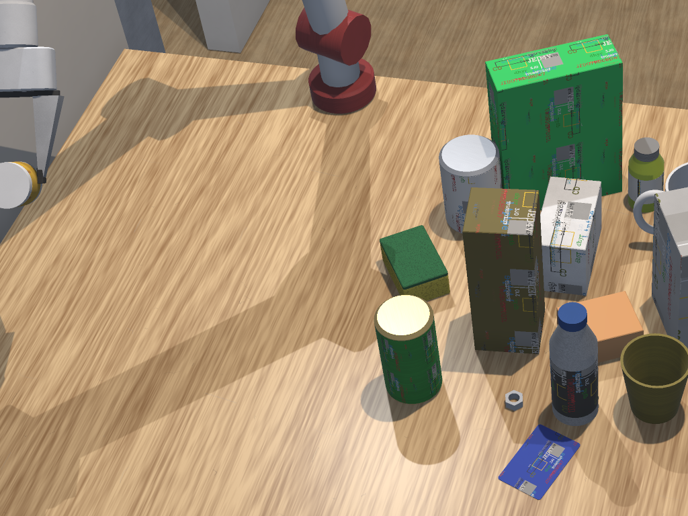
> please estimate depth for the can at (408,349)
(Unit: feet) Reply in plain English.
5.3 feet.
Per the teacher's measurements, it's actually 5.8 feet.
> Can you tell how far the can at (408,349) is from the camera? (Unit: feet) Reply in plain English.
No need to estimate: it's 5.8 feet.
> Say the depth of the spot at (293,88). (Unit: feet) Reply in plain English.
That's 7.6 feet.
